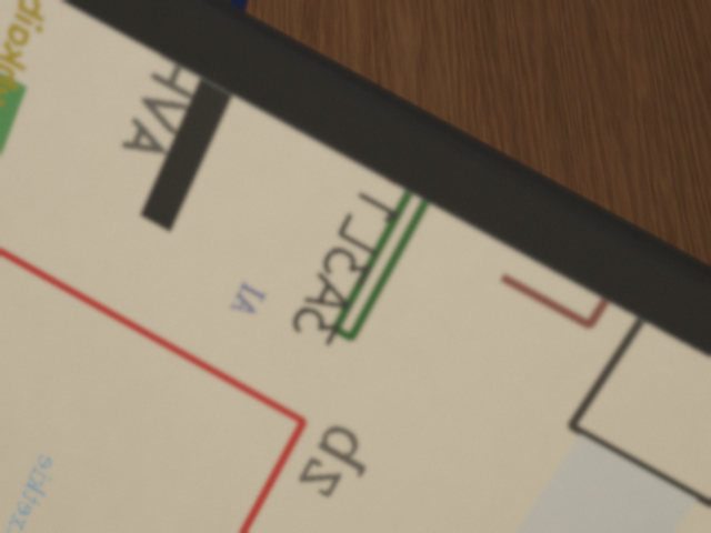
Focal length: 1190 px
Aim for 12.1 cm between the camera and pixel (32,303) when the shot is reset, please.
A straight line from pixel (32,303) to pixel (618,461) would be 8.7 cm long.
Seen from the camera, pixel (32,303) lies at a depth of 17.6 cm.
